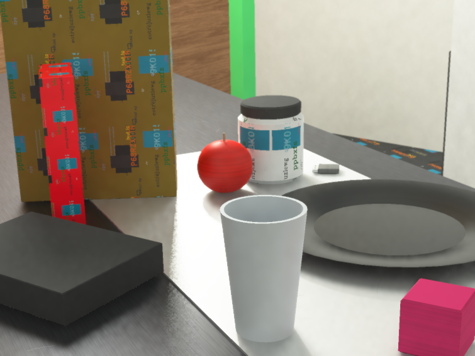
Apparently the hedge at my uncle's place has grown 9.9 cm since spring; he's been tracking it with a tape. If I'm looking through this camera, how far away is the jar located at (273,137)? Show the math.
Actual size ≈ 7.9 cm
Edges: (238, 139), (303, 139)
Apparent size = 303 − 238 = 65 px
Focal length ≈ 850 px
Depth = focal length × actual size ÷ apparent size = 850 × 7.9 ÷ 65 = 103.3 cm
